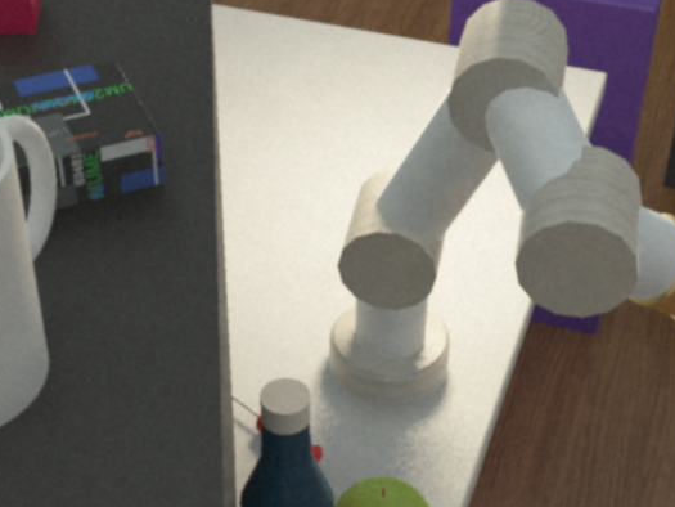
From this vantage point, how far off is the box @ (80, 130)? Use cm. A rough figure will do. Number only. 63
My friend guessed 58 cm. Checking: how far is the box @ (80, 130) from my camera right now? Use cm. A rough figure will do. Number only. 63
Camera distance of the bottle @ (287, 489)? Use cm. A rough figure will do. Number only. 83
